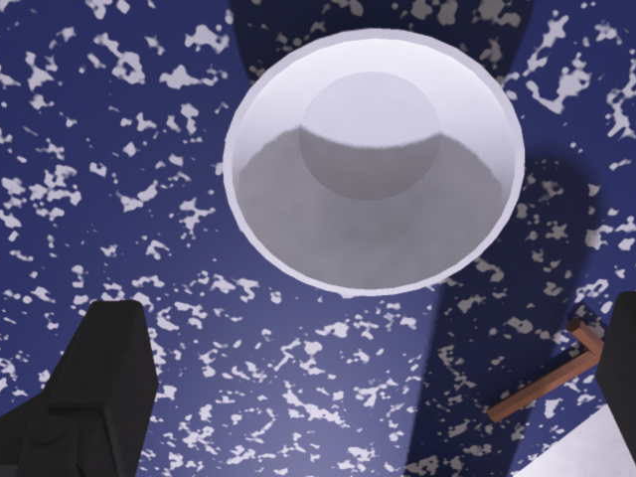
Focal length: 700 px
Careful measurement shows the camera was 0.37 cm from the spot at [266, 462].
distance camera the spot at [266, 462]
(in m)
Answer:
That 0.37 cm doesn't fit this picture. I'd estimate 0.367 metres.
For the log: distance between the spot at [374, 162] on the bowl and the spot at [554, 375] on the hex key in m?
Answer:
about 0.138 metres
